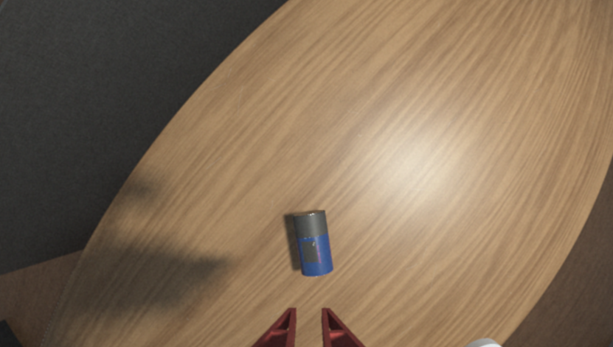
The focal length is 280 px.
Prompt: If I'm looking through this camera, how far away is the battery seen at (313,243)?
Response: I'd estimate 25.6 cm.

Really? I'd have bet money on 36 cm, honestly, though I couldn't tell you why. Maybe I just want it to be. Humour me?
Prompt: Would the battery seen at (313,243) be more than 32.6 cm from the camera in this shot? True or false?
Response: false

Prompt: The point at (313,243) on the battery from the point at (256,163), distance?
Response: It comes to 10.2 cm.

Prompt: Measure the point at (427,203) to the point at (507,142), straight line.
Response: roughly 13.8 cm

